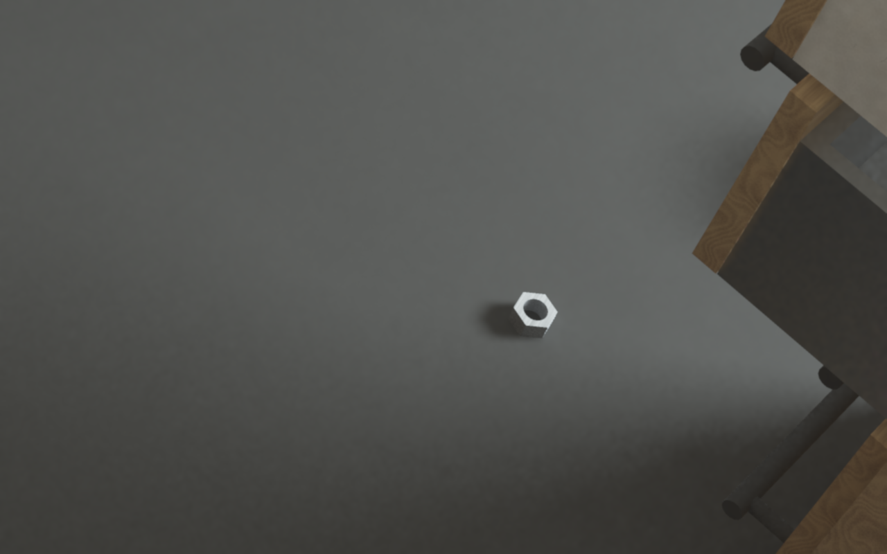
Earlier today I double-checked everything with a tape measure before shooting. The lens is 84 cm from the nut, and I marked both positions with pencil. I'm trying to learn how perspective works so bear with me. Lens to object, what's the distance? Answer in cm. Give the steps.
Depth ≈ 84.0 cm, as given
There's nothing to calculate: the depth is 84.0 cm.
